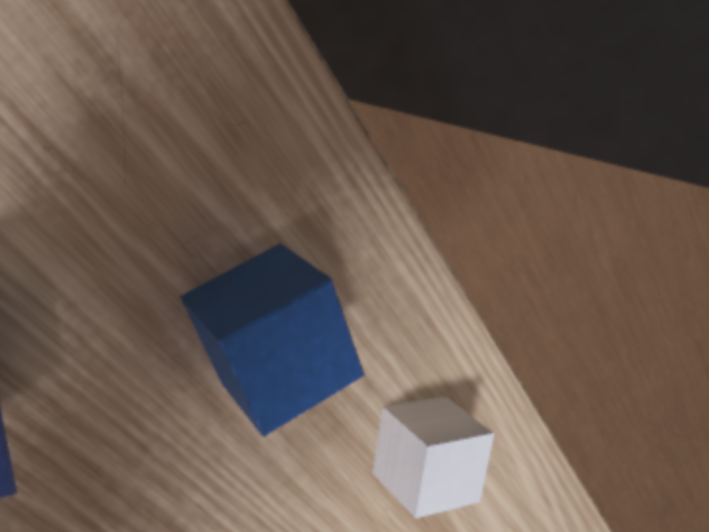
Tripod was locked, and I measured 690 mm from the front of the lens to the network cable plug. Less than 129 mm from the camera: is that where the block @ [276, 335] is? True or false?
False

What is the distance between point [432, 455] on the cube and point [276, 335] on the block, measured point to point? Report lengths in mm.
Around 91 mm

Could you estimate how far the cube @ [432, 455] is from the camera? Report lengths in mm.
Around 263 mm

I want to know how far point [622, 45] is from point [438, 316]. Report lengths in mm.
Around 348 mm

